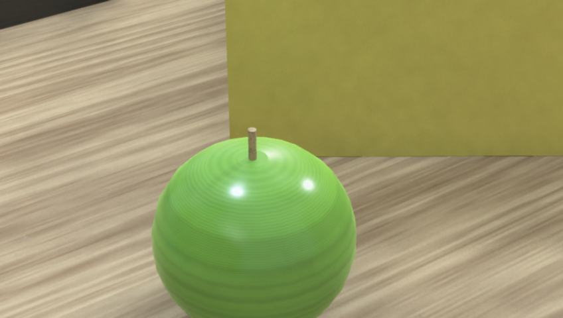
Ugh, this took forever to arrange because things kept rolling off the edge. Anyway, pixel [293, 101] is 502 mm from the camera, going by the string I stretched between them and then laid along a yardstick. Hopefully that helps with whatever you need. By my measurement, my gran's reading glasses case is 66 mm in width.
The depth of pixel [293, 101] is 502 mm.
